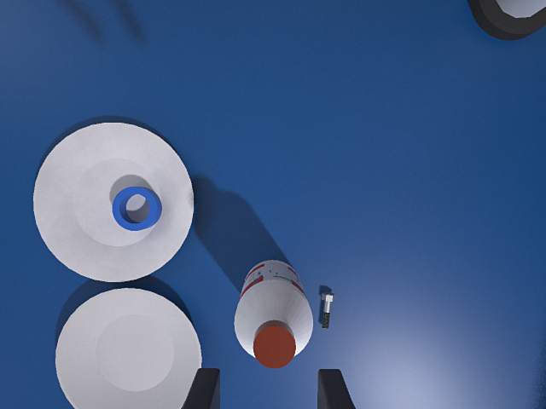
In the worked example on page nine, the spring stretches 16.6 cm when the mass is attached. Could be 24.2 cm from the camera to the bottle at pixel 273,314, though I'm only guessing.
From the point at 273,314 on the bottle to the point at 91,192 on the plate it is 26 cm.
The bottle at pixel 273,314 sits 28.6 cm from the camera.
